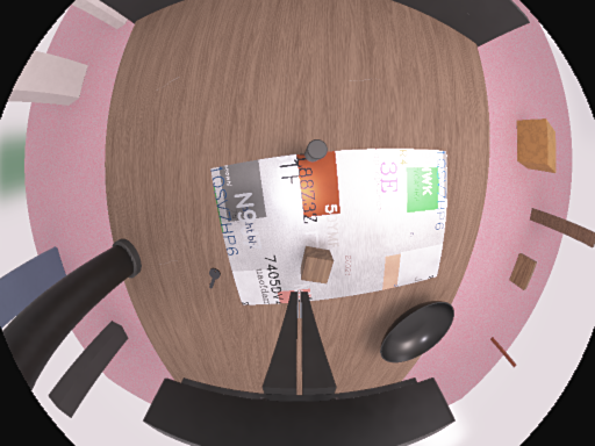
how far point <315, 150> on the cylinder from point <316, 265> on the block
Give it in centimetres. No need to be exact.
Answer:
about 16 cm
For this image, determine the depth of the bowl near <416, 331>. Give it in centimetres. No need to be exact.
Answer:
about 37 cm
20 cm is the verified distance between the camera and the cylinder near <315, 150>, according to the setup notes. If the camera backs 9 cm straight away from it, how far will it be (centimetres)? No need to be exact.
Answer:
29 cm
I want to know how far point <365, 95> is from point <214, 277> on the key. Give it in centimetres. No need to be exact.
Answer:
about 40 cm
